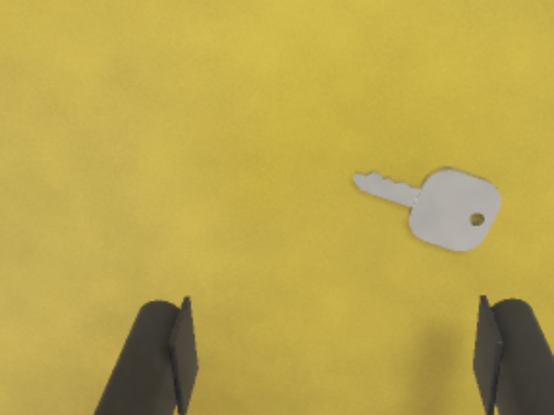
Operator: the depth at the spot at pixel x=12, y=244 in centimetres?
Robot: Along the camera's viewing axis, the spot at pixel x=12, y=244 is 19.7 cm out.
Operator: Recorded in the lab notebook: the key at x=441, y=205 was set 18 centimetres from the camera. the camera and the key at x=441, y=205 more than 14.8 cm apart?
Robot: Yes.
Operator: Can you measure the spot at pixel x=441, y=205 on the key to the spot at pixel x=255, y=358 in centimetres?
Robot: Straight-line distance, the spot at pixel x=441, y=205 on the key to the spot at pixel x=255, y=358: 7.7 cm.
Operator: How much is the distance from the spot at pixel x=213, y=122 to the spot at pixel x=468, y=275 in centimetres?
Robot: Measured point to point, the spot at pixel x=213, y=122 and the spot at pixel x=468, y=275 are 8.5 cm apart.
